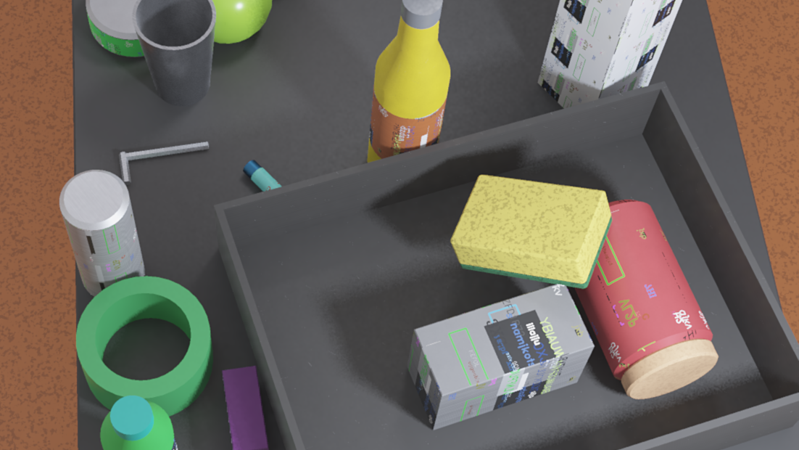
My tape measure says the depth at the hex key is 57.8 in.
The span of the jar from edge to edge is 3.8 in.
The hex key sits 57.8 in from the camera.
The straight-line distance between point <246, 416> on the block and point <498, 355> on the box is 9.4 in.
